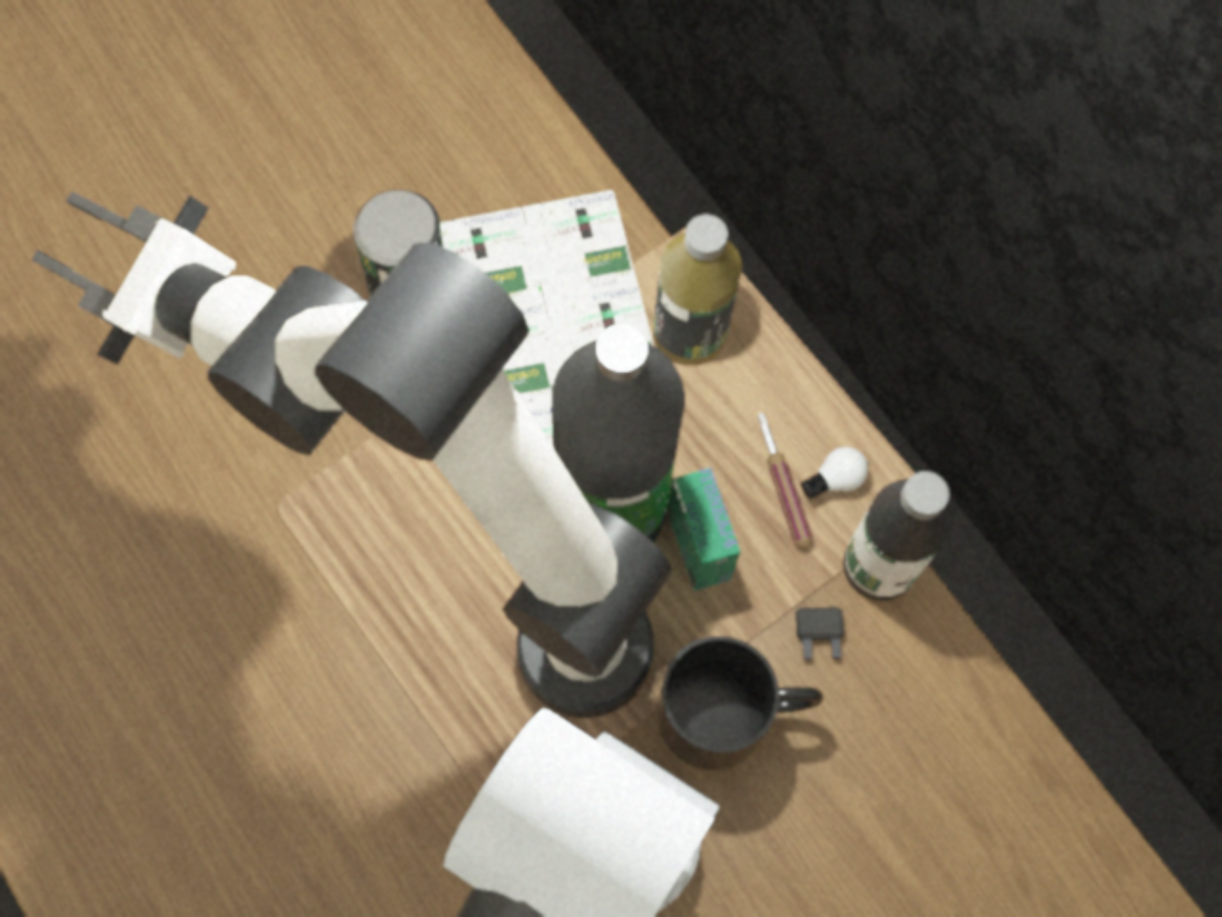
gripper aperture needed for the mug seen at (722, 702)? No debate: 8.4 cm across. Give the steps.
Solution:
Physical span = 8.4 cm (as stated)
Answer: 8.4 cm
